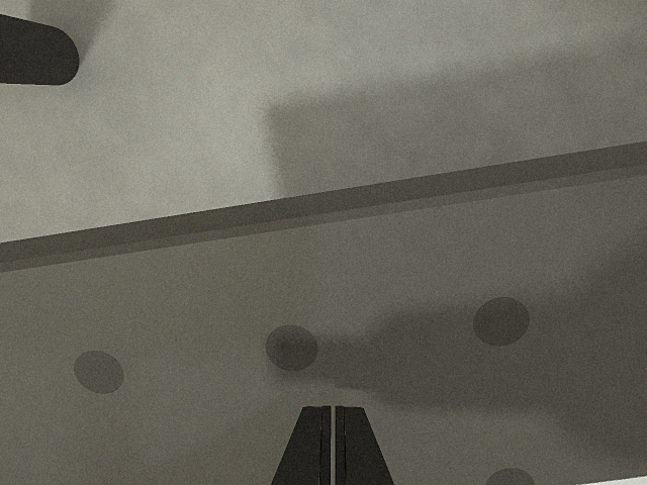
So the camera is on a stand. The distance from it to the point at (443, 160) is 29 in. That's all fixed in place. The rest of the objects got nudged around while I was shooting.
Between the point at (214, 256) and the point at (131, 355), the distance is 1.5 in.
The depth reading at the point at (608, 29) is 26.2 in.
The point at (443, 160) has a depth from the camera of 29 in.
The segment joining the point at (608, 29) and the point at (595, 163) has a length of 28.8 in.
